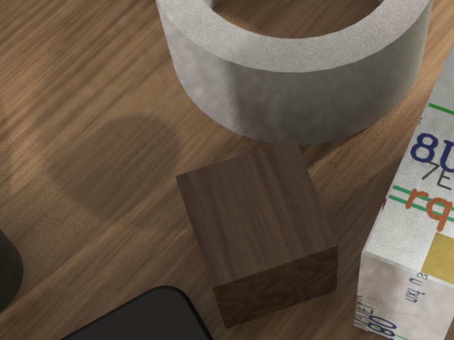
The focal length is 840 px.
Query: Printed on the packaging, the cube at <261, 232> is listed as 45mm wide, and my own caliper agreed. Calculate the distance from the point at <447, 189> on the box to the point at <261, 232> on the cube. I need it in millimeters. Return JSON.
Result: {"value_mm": 68}
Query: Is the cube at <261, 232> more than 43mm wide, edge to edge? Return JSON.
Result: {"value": true}
